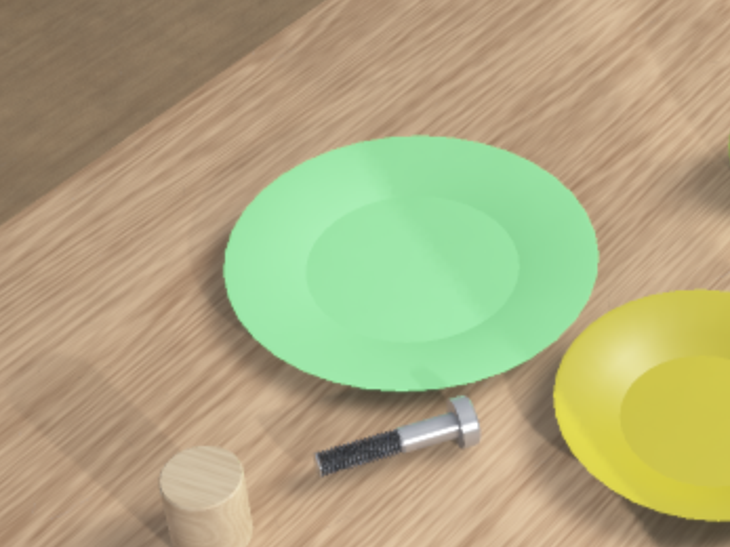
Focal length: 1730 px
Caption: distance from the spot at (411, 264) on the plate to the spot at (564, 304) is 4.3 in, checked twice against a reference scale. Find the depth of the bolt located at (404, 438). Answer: 39.2 in
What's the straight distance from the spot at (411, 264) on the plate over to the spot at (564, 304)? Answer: 4.3 in
